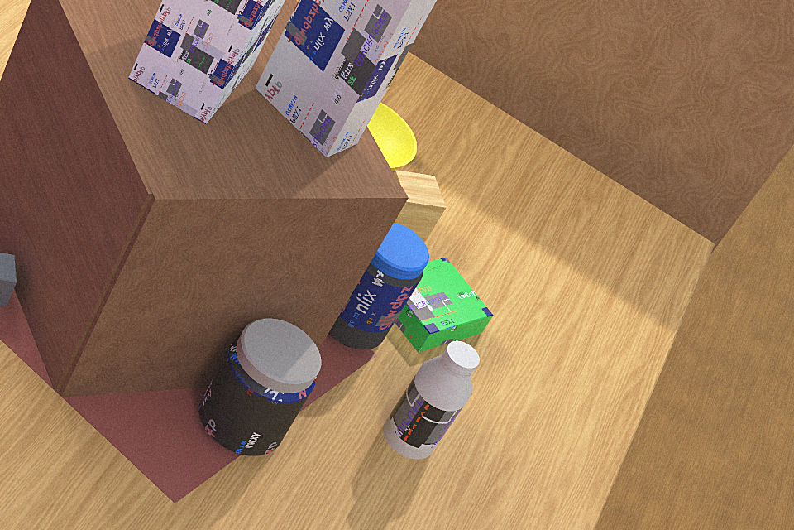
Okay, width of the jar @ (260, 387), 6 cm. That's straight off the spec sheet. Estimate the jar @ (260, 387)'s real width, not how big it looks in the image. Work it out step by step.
Actual size: about 6.0 cm (given)
There's nothing to calculate: the width is 6.0 cm.
